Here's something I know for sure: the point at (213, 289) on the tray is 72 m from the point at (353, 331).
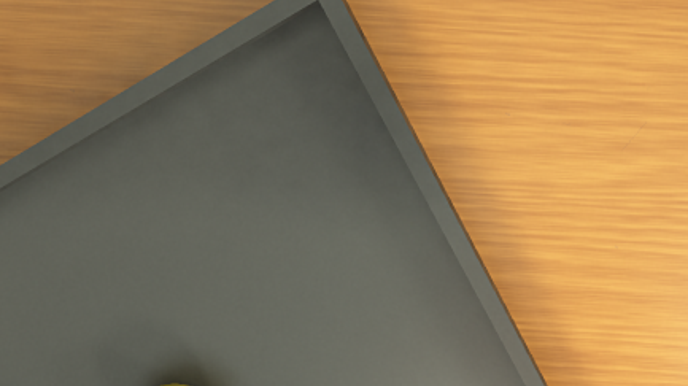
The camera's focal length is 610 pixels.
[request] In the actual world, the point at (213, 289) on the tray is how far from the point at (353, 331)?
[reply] Roughly 72 mm. The 72 m figure must have the wrong number or unit.
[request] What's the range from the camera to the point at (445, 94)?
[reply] Around 266 mm.
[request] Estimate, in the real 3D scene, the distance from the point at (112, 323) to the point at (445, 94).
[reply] Around 197 mm.
